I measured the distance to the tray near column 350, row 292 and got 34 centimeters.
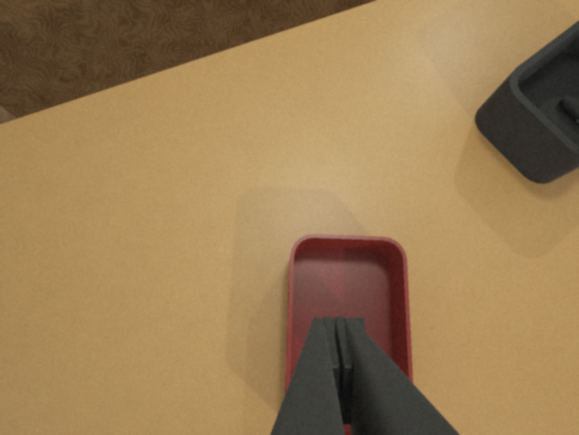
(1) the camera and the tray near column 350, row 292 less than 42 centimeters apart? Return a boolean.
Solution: True
